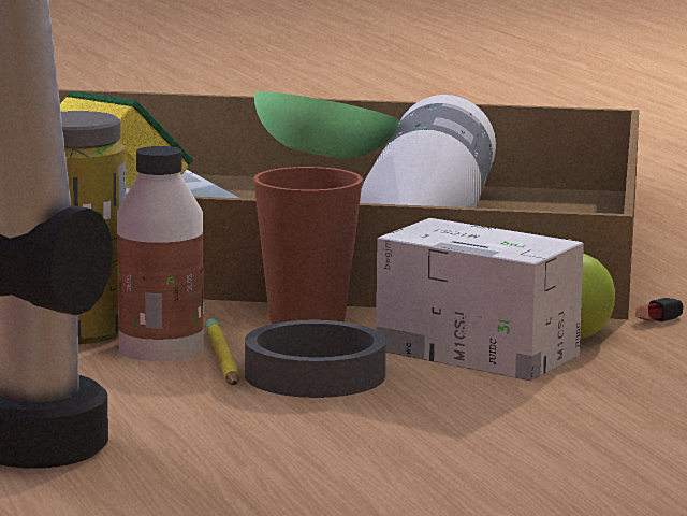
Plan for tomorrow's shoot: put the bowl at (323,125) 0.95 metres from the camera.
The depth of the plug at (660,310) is 1.57 metres.
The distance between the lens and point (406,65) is 2.59 metres.
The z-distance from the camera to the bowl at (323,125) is 1.78 metres.
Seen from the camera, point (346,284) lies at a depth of 1.55 metres.
